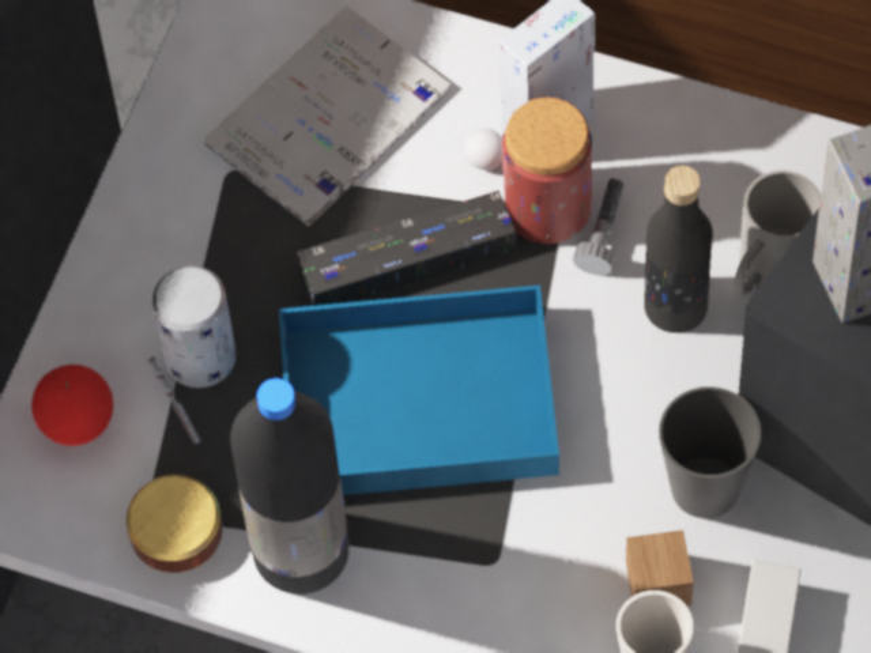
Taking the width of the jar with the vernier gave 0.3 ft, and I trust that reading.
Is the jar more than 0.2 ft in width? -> Yes
